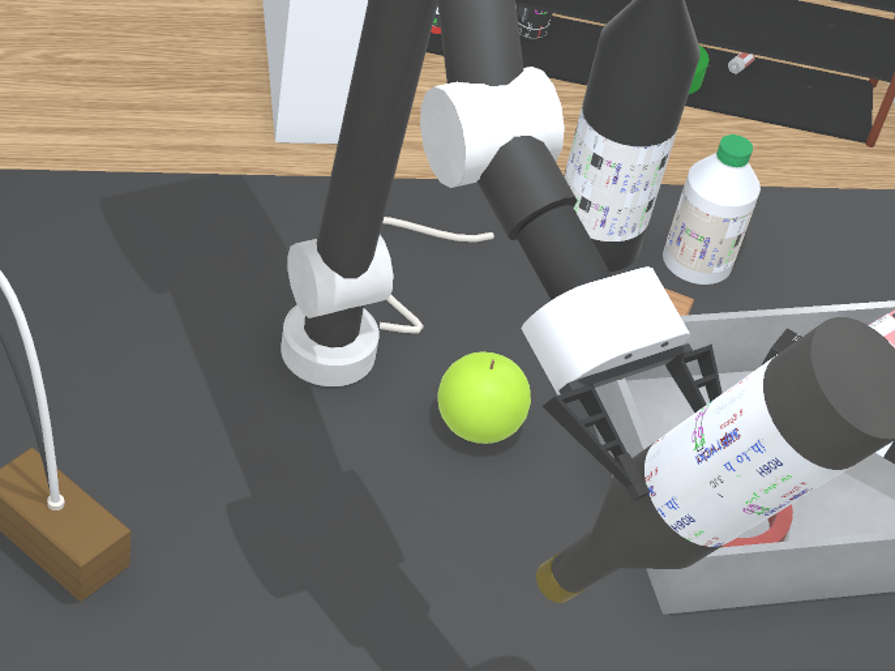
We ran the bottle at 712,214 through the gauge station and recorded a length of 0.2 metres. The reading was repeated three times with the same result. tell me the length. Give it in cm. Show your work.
Actual size ~ 20.0 cm (your figure)
Answer: 20.0 cm
